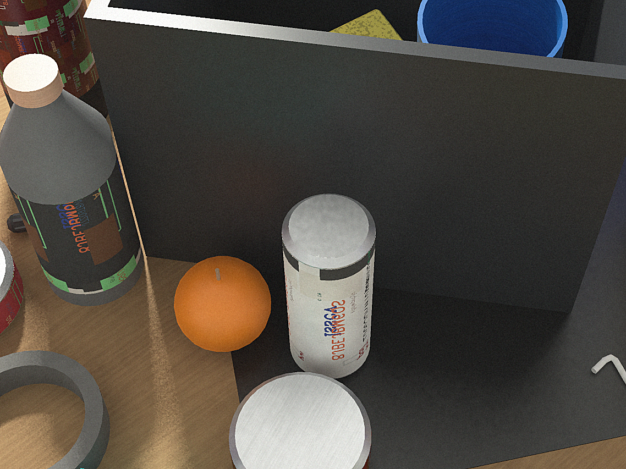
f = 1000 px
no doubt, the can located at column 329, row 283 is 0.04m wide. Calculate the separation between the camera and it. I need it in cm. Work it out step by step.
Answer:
Actual size = 4.0 cm (your figure)
Opposite edges: (285, 286), (372, 286)
Apparent size = 372 − 285 = 87 px
Depth = focal length × actual size / apparent size = 1000 × 4.0 / 87 = 46.0 cm
